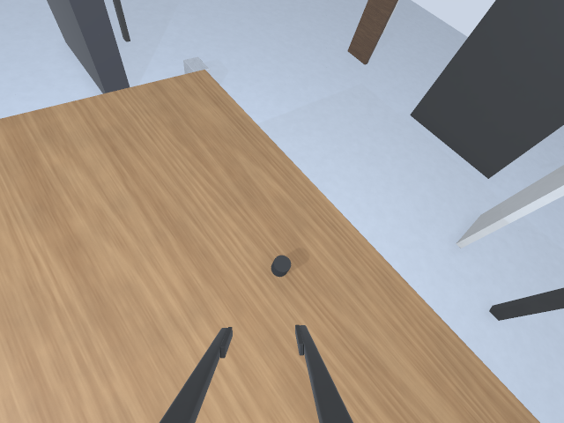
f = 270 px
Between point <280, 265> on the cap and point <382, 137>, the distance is 1.995 metres.
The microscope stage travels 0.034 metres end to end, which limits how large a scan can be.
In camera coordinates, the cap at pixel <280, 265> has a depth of 0.37 metres.
